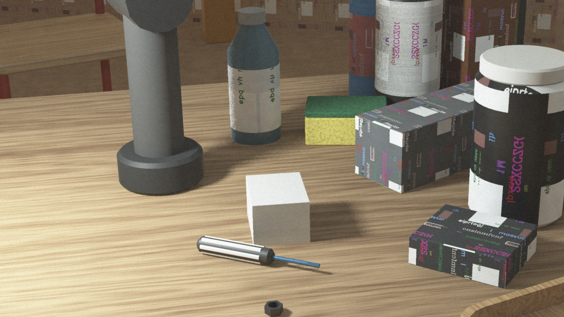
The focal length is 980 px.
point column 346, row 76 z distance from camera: 133 centimetres.
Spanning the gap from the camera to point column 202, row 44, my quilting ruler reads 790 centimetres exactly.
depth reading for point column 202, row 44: 790 centimetres.
